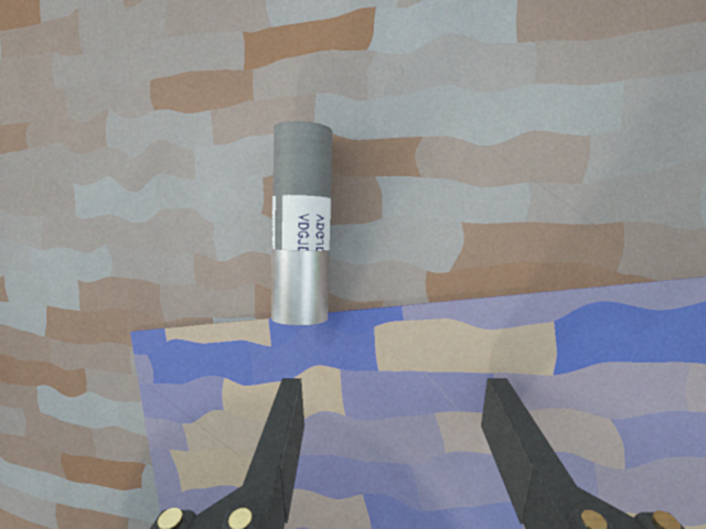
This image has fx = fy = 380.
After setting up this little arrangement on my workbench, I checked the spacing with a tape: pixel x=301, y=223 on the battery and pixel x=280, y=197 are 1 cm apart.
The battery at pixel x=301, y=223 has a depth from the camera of 11 cm.
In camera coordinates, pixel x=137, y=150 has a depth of 15 cm.
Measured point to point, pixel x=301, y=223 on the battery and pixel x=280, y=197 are 1 cm apart.
